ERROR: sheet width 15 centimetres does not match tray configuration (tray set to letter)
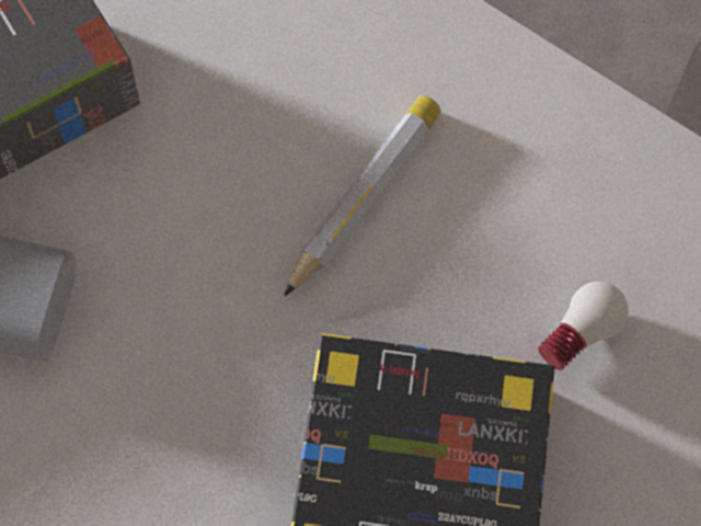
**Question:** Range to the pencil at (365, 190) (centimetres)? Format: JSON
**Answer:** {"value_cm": 59.3}

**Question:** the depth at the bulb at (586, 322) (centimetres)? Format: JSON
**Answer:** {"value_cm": 56.9}

